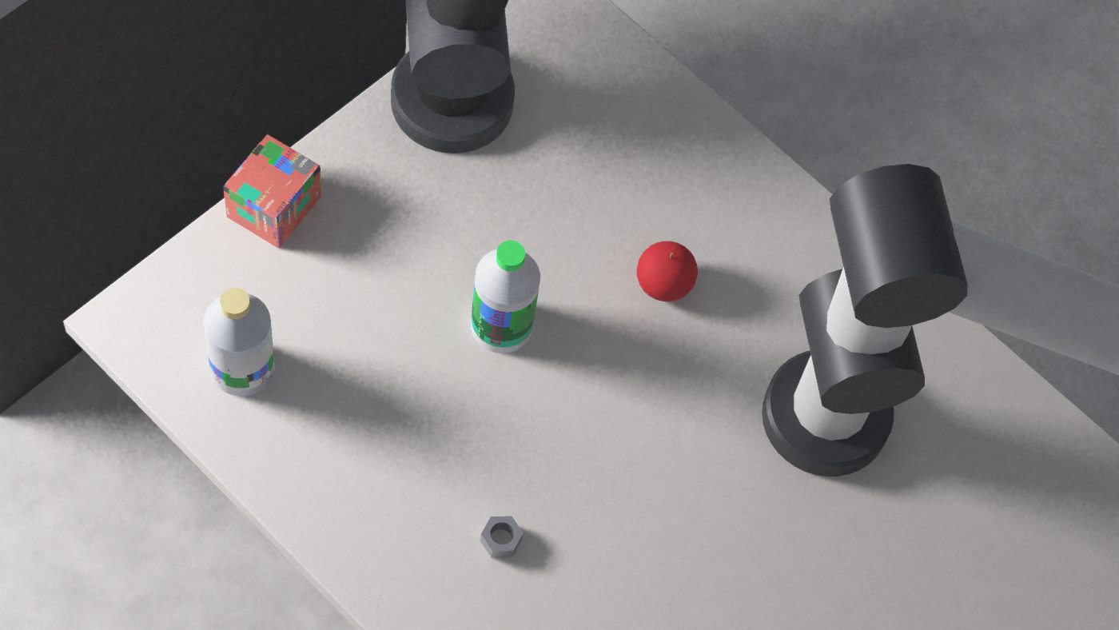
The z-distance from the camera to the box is 2.4m.
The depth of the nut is 2.3m.
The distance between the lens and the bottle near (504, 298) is 2.3m.
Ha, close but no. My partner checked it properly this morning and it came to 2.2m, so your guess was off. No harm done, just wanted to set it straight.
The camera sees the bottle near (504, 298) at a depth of 2.2m.
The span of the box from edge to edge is 0.1m.
